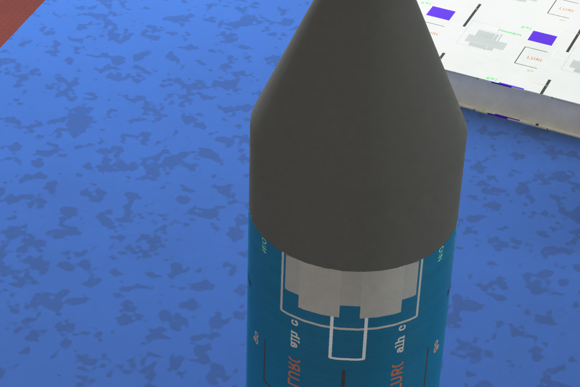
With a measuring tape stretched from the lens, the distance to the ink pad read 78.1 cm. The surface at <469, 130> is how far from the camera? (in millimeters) Maybe 894 mm.
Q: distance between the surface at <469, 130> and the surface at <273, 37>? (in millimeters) About 146 mm, straight-line.
